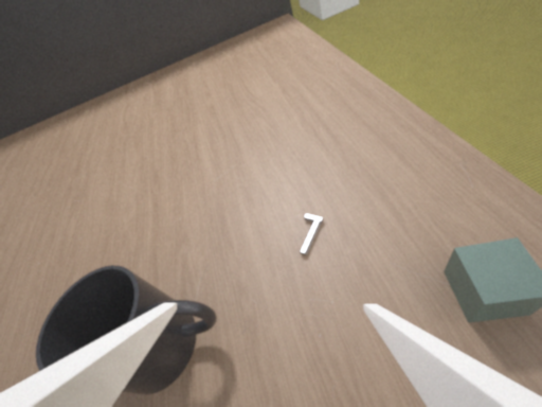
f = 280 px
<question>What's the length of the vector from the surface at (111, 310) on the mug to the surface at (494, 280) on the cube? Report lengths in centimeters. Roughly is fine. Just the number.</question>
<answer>29</answer>
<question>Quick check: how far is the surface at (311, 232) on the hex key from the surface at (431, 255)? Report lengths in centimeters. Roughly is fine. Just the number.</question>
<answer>10</answer>
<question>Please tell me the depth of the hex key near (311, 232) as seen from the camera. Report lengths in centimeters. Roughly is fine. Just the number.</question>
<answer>27</answer>
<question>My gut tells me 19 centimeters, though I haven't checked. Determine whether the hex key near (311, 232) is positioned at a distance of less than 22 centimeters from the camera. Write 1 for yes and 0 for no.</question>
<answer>0</answer>
